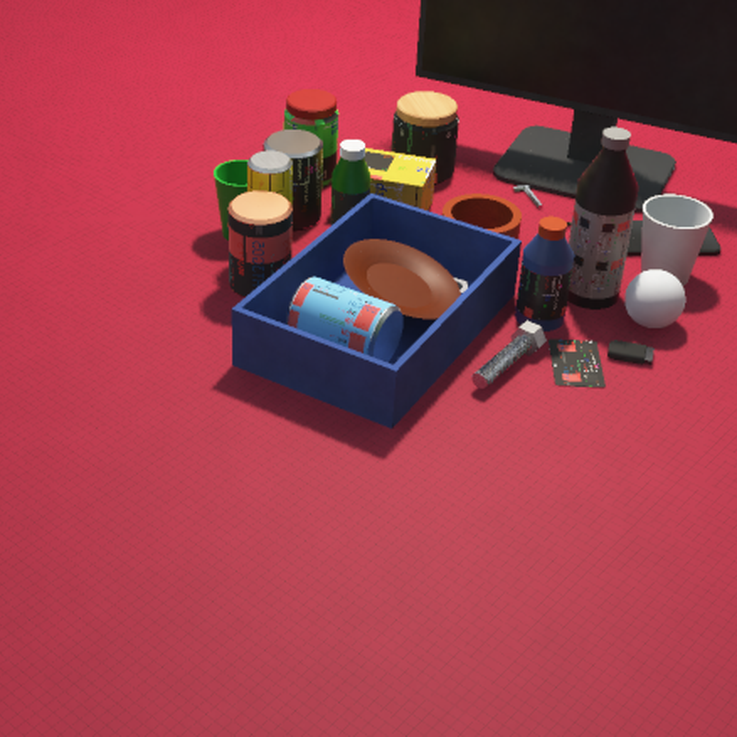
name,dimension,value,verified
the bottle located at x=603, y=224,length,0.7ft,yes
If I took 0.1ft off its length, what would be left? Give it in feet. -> 0.6ft.
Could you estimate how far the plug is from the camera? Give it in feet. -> 4.9ft.
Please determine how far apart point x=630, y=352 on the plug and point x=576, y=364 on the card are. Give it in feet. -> 0.2ft.
